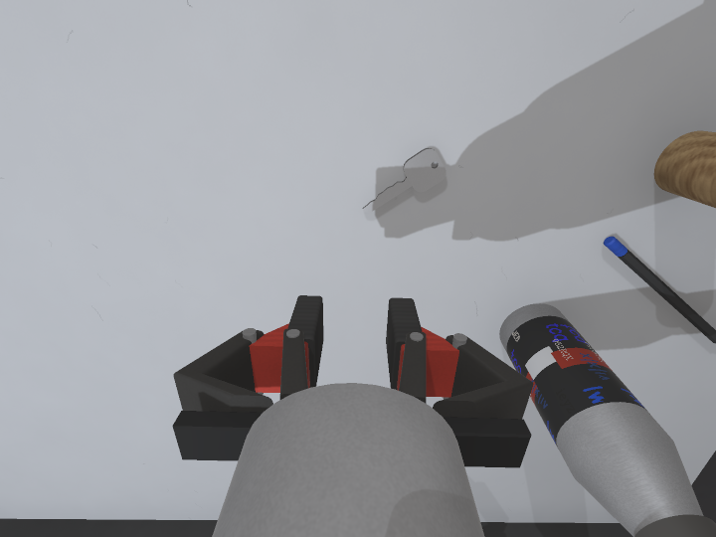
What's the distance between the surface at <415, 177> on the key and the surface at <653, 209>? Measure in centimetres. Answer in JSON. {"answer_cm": 14.8}
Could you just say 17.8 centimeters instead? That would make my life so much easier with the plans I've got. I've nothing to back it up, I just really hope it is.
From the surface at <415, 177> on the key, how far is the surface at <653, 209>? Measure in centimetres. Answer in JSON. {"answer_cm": 14.8}
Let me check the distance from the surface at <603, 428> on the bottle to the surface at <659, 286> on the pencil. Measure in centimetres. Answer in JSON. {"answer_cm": 12.6}
